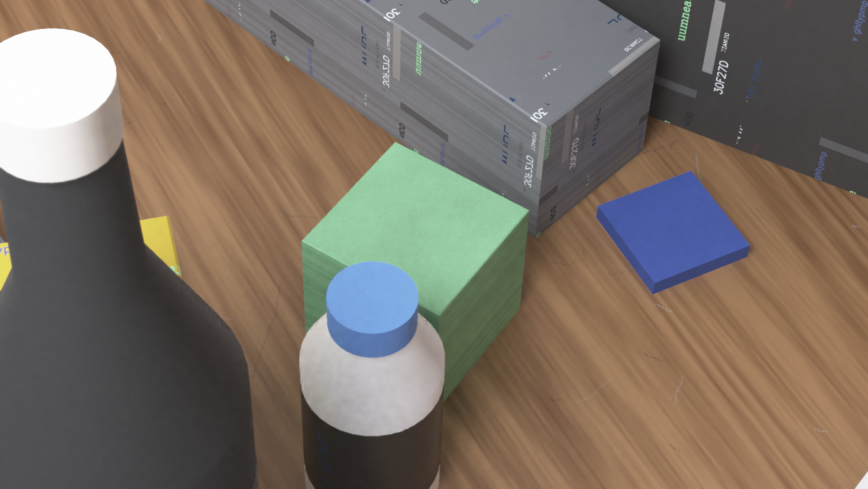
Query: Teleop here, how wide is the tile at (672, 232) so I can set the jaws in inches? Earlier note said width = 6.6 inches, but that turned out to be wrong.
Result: Approximately 1.9 inches.
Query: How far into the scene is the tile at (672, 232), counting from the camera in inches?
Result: Approximately 30.2 inches.
